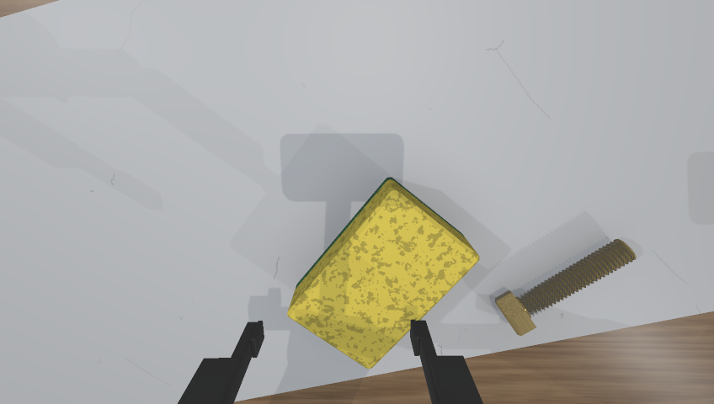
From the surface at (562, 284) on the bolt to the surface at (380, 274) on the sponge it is 0.118 m.
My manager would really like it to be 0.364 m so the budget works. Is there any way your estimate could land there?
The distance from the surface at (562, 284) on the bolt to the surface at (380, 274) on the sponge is 0.118 m.
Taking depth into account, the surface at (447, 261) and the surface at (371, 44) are 0.129 m apart.
